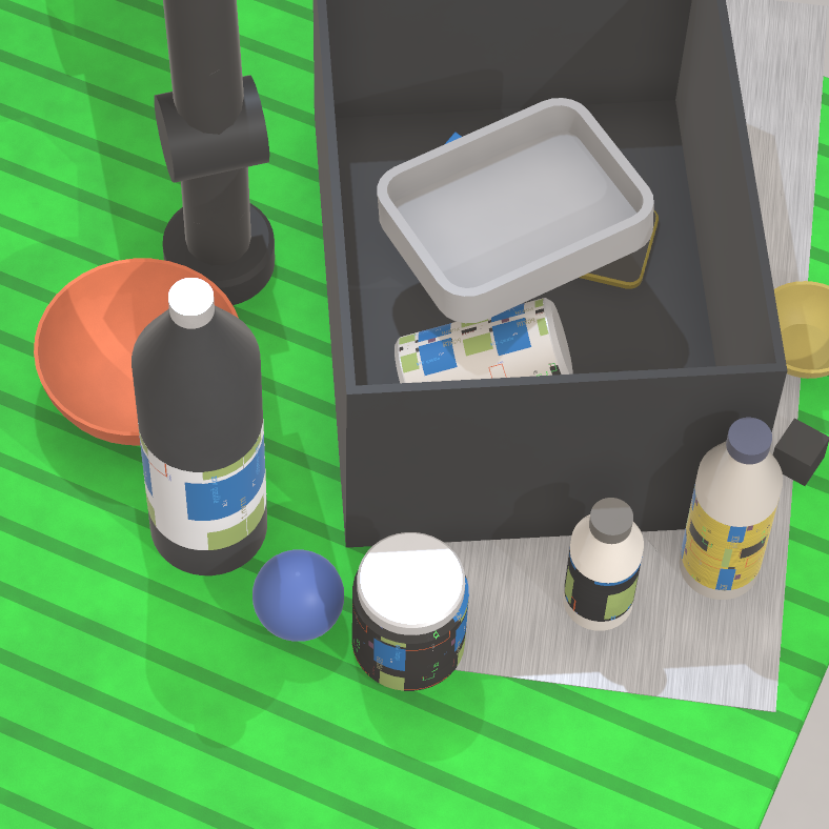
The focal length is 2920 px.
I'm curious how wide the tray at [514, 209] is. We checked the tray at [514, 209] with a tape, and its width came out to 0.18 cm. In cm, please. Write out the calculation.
0.18 cm can't be right, so I'll go by the picture.
Distance: about 217.0 cm
Opposite edges: (404, 259), (625, 158)
Apparent size = sqrt((625 - 404)^2 + (259 - 158)^2) = 243 px
Actual size = distance * apparent size / focal length = 217.0 * 243 / 2920 = 18.1 cm
